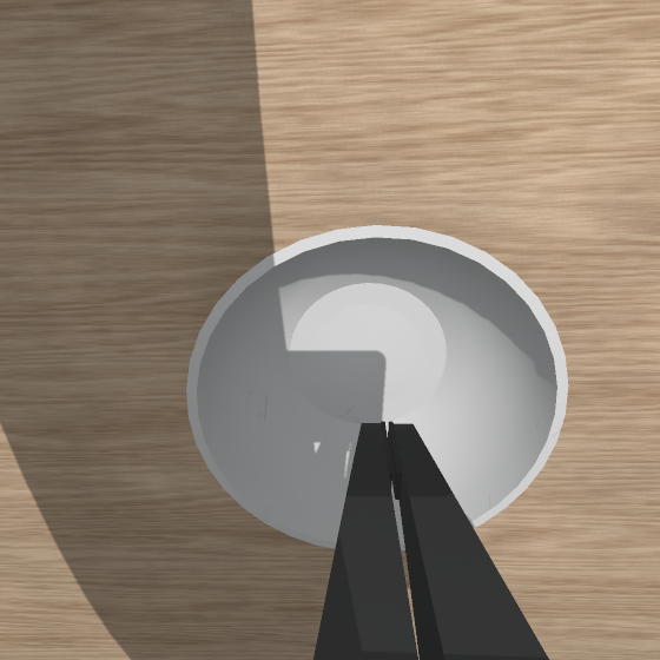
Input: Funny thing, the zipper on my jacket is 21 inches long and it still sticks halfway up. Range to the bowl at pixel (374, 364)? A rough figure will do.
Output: Approx. 7 inches
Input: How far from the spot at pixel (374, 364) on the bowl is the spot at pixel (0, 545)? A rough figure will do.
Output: Approx. 8 inches
